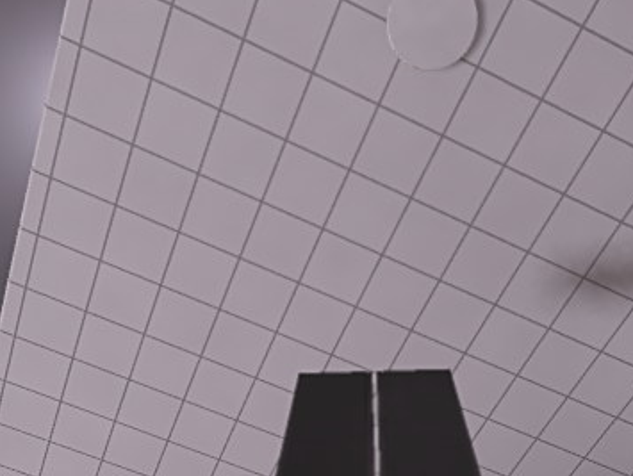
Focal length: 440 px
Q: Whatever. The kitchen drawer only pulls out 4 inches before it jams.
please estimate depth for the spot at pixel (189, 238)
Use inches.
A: 5.6 inches
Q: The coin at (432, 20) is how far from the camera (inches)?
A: 4.3 inches
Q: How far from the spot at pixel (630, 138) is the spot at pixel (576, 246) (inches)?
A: 1.3 inches
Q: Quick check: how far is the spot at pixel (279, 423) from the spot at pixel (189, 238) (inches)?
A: 2.9 inches
